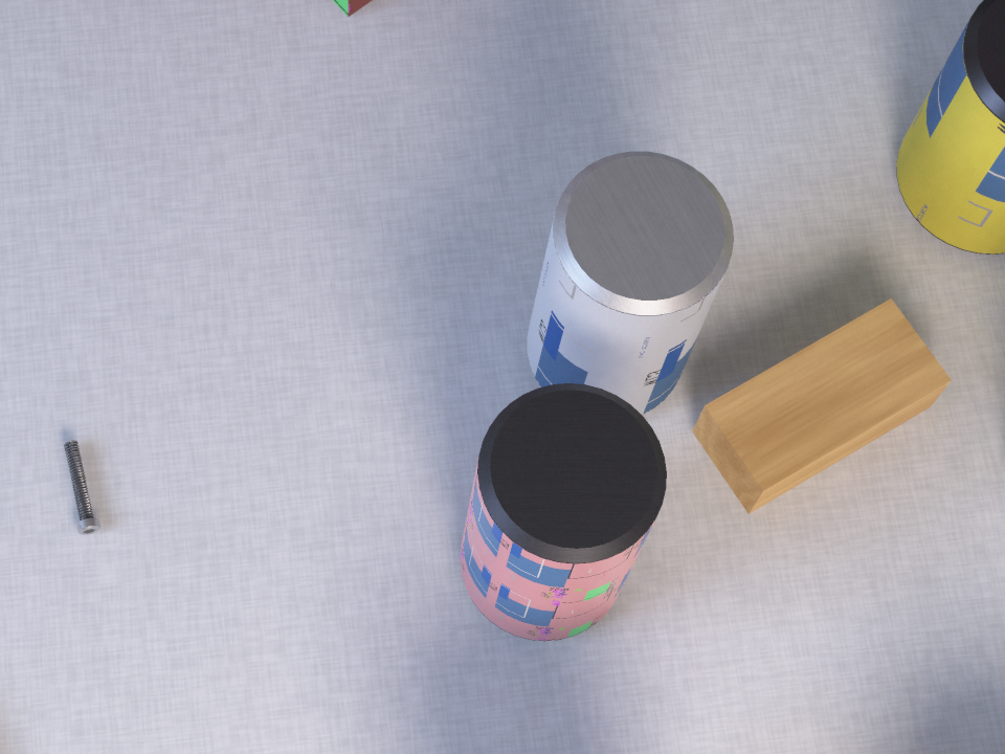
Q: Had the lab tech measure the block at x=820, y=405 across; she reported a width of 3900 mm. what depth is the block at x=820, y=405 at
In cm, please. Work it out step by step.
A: 3900 mm can't be right, so I'll go by the picture.
True span ≈ 4.5 cm
Edge pixels: (792, 355), (850, 453)
Span in the image = √((850 - 792)² + (453 - 355)²) = 114 px
Focal length ≈ 2040 px
Depth = focal length × true span / span in the image = 2040 × 4.5 / 114 = 80.5 cm
